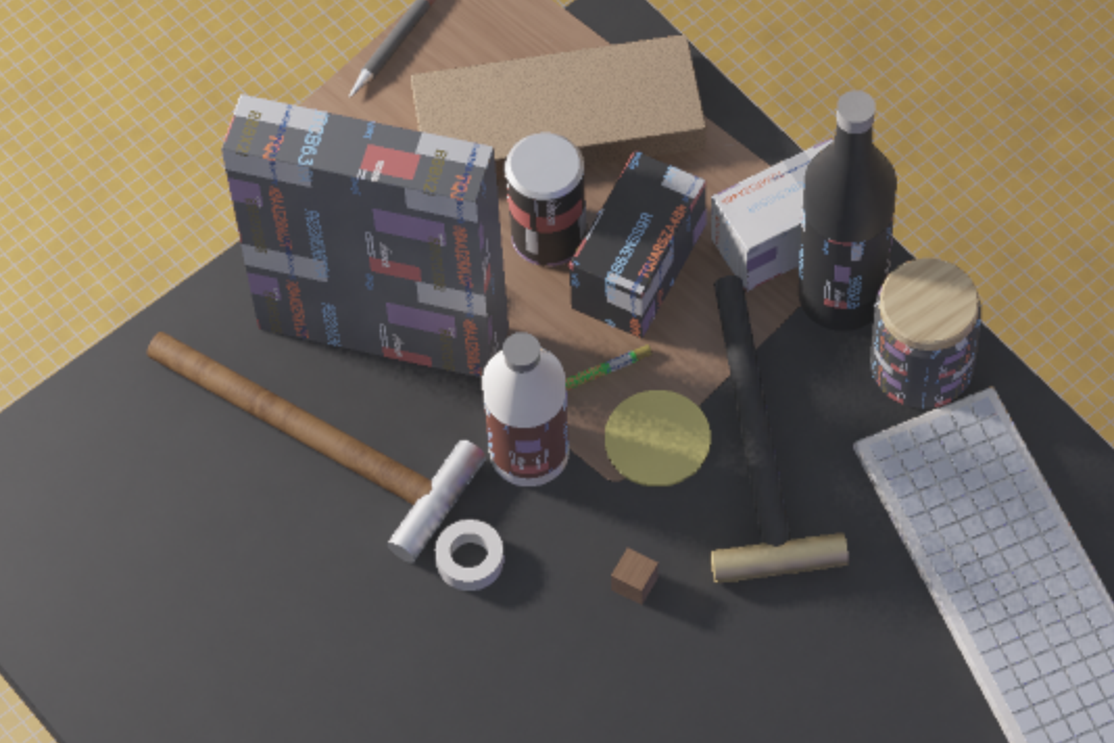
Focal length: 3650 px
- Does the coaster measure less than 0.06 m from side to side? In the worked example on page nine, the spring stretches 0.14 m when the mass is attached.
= no
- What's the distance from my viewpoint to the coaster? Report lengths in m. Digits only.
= 3.07
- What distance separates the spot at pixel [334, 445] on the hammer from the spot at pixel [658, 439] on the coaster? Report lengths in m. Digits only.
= 0.27
